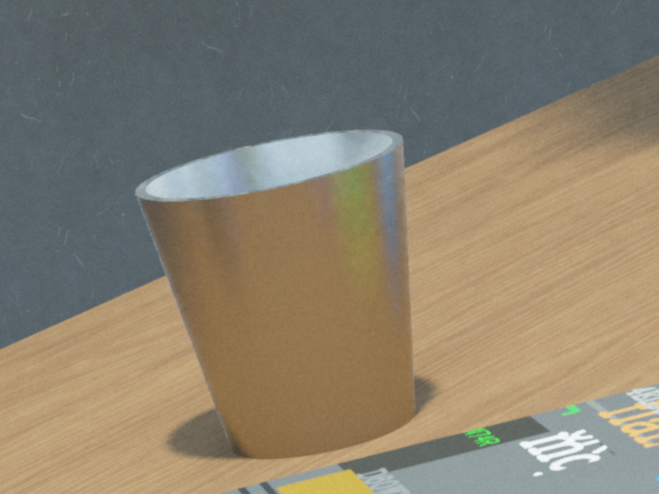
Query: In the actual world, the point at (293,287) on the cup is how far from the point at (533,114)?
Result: 0.472 m
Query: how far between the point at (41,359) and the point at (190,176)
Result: 0.169 m
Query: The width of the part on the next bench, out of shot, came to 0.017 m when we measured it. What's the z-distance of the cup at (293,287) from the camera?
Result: 1.007 m
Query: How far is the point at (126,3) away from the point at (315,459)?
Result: 0.445 m
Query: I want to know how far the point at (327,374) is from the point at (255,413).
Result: 0.023 m
